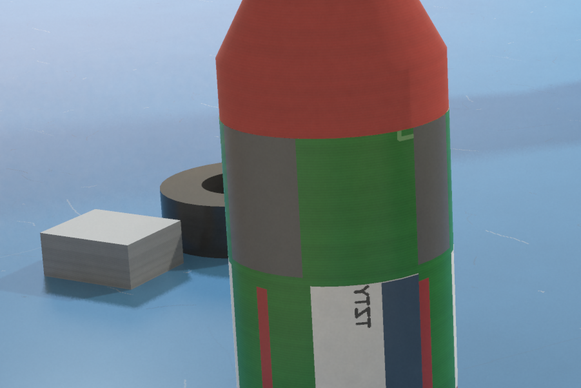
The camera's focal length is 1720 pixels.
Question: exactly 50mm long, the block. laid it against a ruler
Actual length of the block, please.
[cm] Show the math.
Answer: Physical span ≈ 5.0 cm (your figure)
No estimate is needed, so the answer is 5.0 cm.
